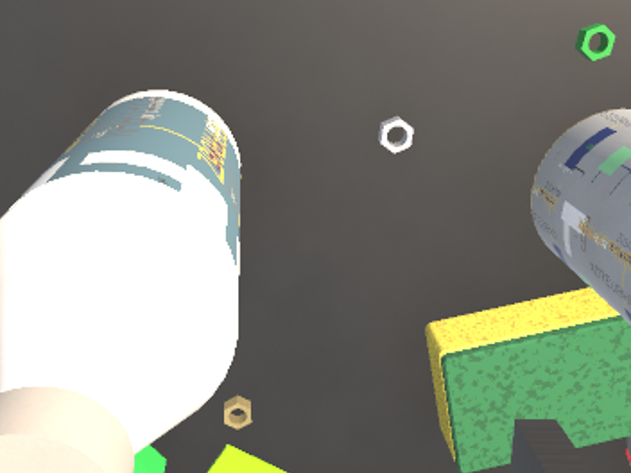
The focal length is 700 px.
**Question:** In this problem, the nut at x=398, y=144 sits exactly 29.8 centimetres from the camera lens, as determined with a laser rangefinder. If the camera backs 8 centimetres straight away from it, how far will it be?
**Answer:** 37.8 centimetres

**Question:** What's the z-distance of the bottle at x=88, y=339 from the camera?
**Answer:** Around 13.2 centimetres

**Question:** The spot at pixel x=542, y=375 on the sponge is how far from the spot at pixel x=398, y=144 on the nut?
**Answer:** Around 12 centimetres

